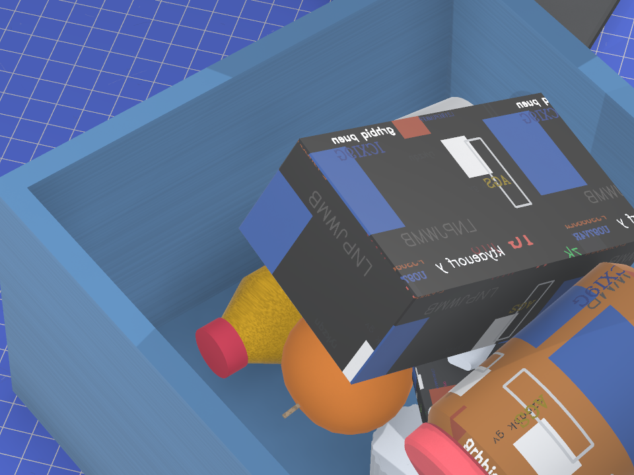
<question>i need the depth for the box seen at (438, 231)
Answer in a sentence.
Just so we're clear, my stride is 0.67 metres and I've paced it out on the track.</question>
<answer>I'd estimate 1.27 metres.</answer>
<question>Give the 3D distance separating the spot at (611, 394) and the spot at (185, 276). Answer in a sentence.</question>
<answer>My estimate is 0.32 metres.</answer>
